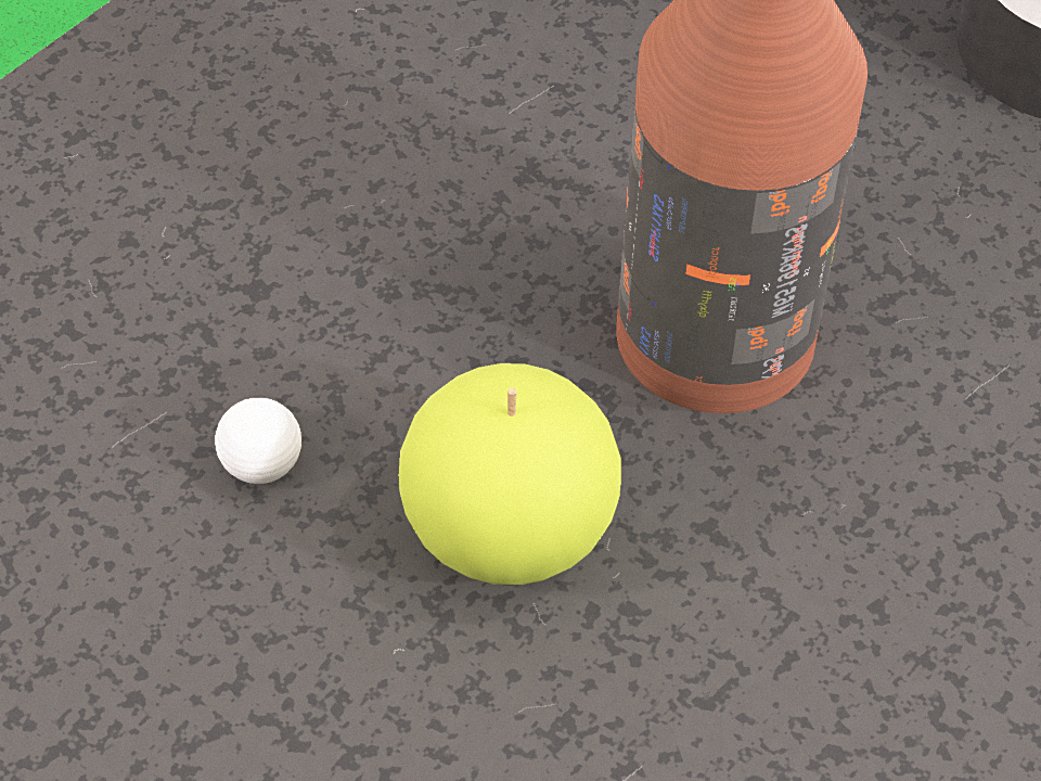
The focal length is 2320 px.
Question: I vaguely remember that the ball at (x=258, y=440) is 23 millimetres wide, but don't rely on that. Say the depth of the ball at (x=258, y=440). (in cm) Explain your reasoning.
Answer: Actual size ≈ 2.5 cm
Opposite edges: (216, 440), (300, 440)
Apparent size = 300 − 216 = 84 px
Distance from the camera = focal length × actual size ÷ apparent size = 2320 × 2.5 ÷ 84 = 69.0 cm
